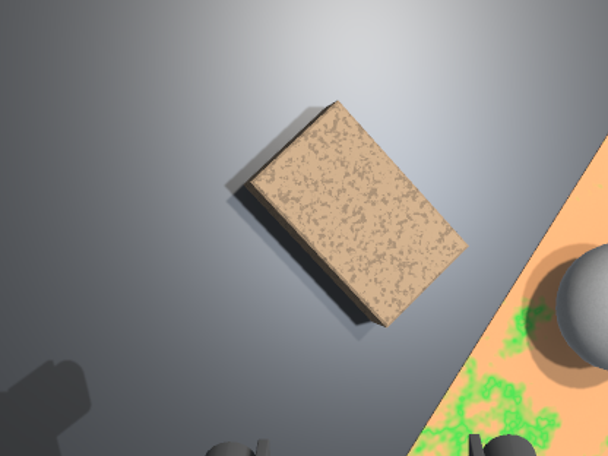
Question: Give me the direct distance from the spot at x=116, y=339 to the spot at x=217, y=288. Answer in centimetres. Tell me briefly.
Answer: 3.5 centimeters

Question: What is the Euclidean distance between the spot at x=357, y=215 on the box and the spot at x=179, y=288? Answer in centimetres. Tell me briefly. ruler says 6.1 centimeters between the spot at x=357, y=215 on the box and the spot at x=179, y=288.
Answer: It comes to 6.1 centimeters.

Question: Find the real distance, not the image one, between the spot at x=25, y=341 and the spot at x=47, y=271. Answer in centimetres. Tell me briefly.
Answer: Straight line: 2.2 centimeters.

